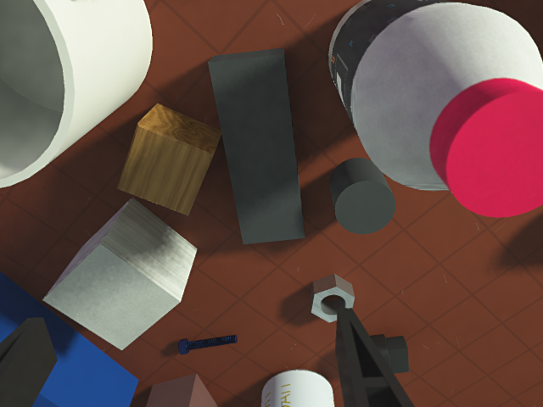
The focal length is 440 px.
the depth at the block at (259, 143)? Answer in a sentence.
The distance from the camera to the block at (259, 143) is 220 millimeters.
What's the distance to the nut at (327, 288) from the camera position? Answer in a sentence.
The distance from the camera to the nut at (327, 288) is 270 millimeters.
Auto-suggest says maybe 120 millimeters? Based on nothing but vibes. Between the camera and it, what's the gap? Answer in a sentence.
The camera sees the nut at (327, 288) at a depth of 270 millimeters.
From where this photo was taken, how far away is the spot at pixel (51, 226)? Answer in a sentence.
The camera sees the spot at pixel (51, 226) at a depth of 269 millimeters.
